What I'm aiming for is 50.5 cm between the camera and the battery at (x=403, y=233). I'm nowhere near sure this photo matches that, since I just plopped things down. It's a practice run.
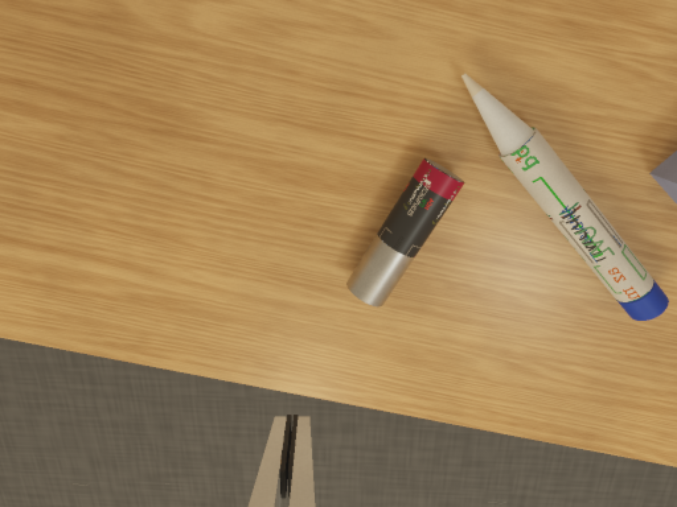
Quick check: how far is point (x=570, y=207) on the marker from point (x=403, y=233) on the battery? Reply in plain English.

~7.2 cm

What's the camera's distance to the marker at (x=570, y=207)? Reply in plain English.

It's roughly 20.8 cm from the lens.

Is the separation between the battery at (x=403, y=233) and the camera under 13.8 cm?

no

